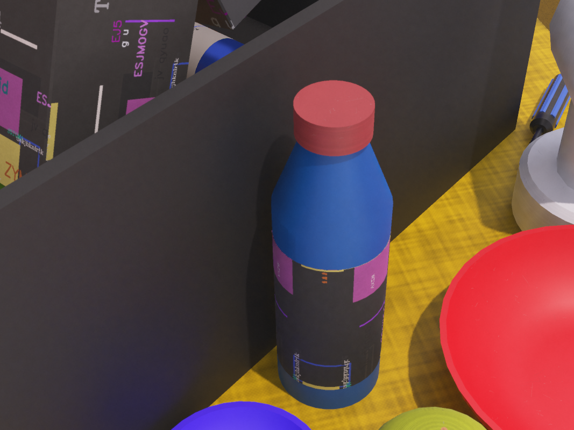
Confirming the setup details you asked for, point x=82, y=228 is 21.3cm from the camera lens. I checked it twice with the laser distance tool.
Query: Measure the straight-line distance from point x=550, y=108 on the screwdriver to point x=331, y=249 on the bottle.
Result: I get 20.4cm.
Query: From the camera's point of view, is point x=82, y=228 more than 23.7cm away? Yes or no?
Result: no
